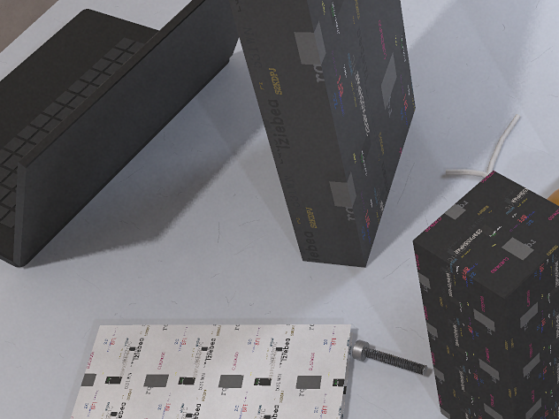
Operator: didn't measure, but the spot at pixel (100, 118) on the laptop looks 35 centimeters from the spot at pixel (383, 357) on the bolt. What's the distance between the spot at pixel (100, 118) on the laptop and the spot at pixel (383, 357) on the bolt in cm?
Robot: 29.3 centimeters
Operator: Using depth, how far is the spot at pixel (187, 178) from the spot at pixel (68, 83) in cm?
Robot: 20.8 centimeters
